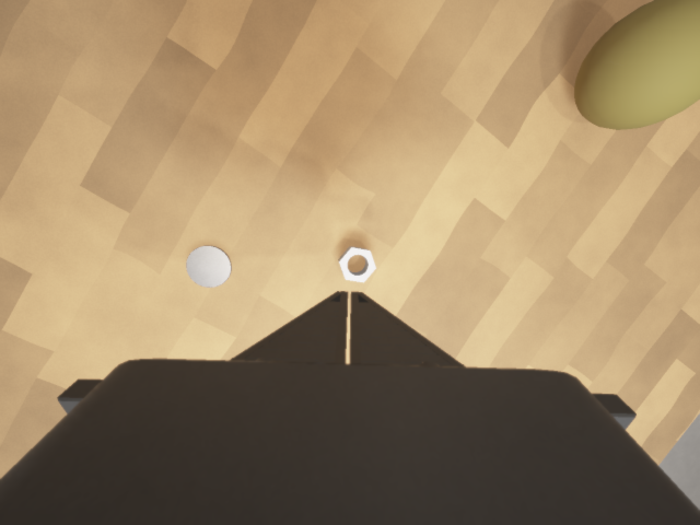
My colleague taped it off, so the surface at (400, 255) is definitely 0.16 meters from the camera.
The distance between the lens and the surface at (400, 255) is 0.16 meters.
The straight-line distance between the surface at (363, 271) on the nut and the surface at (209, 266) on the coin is 0.09 meters.
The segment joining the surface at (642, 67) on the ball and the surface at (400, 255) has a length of 0.14 meters.
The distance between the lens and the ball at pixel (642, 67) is 0.12 meters.
